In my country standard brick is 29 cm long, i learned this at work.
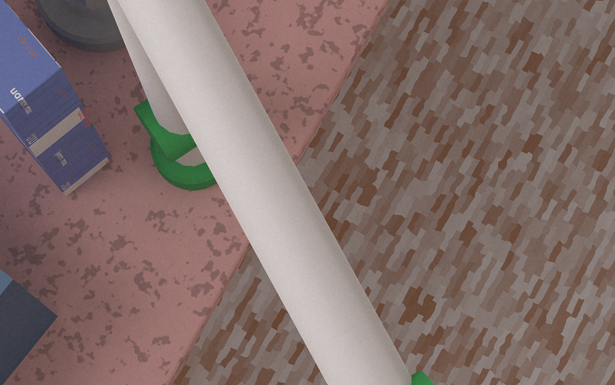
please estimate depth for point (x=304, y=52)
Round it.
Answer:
Roughly 150 cm
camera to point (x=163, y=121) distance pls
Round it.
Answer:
Roughly 131 cm
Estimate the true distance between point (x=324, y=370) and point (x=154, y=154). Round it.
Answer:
Roughly 57 cm
